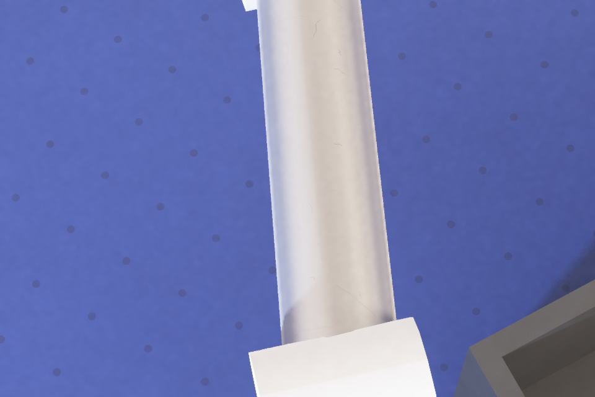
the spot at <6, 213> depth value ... 1.42 m
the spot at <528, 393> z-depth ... 1.38 m
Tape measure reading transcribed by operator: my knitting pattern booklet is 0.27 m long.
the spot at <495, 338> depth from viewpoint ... 1.22 m
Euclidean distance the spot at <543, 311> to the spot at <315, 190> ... 0.37 m
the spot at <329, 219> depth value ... 0.88 m
